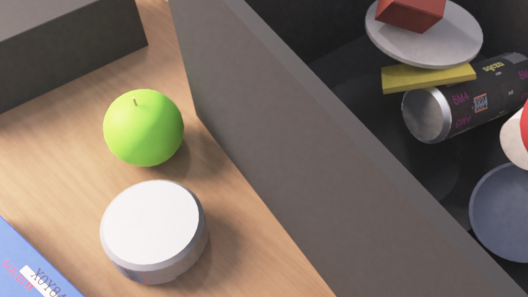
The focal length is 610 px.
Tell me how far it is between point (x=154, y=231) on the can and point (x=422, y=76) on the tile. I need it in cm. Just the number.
25.2

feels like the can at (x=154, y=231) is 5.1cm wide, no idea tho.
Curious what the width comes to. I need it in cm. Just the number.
8.3

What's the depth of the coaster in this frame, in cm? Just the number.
51.7

